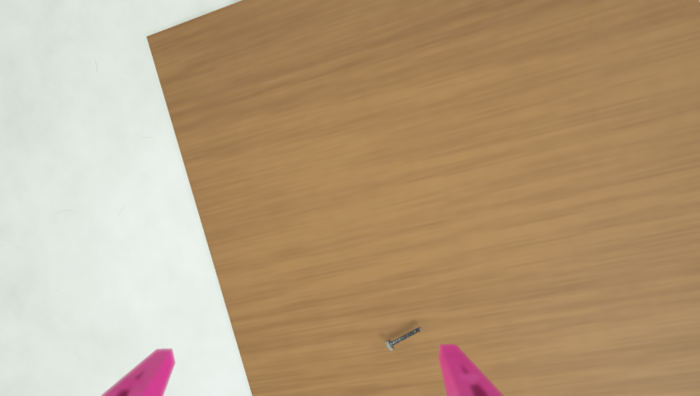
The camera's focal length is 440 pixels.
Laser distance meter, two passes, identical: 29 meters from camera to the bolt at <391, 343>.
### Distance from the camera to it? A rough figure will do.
That 29 meters doesn't fit this picture. I'd estimate 0.3 meters.

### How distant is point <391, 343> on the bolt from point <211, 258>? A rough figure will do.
0.14 meters

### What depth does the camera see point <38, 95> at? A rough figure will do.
0.34 meters

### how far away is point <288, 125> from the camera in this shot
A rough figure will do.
0.3 meters

